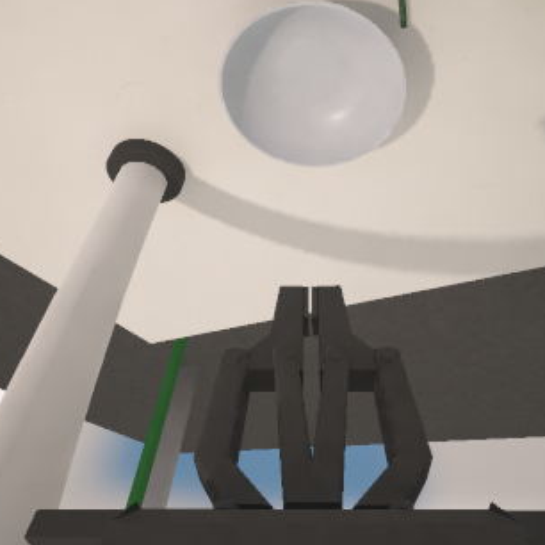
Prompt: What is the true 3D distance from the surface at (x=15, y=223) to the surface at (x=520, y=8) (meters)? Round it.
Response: 0.69 meters.

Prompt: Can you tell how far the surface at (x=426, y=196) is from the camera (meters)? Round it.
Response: 0.5 meters.

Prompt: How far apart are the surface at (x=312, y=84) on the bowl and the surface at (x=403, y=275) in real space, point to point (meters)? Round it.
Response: 0.35 meters.

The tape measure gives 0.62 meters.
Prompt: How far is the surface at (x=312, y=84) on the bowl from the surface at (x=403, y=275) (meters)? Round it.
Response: 0.62 meters.

